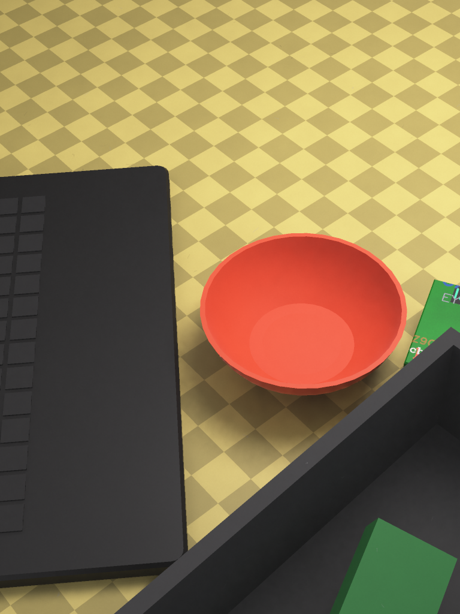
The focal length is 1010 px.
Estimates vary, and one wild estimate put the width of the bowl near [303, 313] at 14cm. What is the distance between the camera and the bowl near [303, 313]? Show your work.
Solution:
True size ≈ 12.1 cm
Opposite edges: (200, 314), (406, 314)
Apparent size = 406 - 200 = 206 px
Distance from the camera = focal length · true size / apparent size = 1010 · 12.1 / 206 = 59.3 cm
